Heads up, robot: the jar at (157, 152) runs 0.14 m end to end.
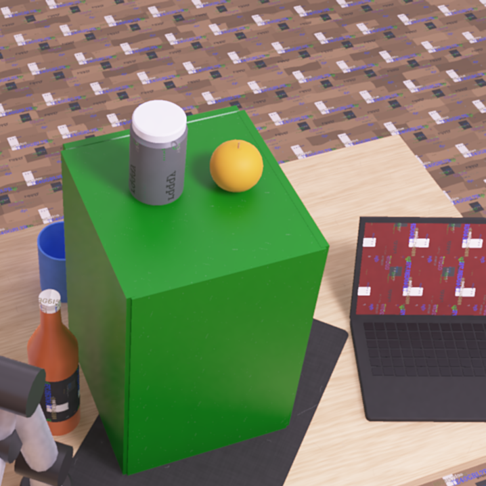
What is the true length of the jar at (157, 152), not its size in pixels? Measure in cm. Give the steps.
Actual size ≈ 14.0 cm (from the question)
Answer: 14.0 cm
